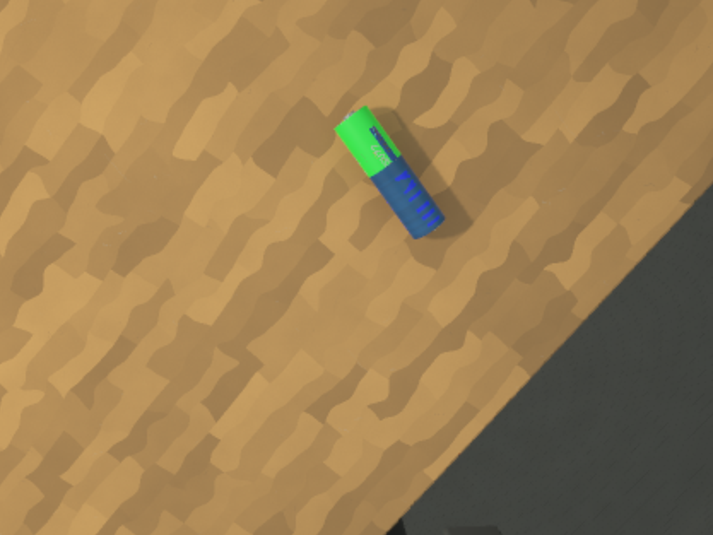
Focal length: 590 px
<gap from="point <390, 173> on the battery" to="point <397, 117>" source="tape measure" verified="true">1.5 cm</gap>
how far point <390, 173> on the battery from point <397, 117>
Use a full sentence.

Going straight from point <390, 173> on the battery to point <397, 117> covers 1.5 cm.

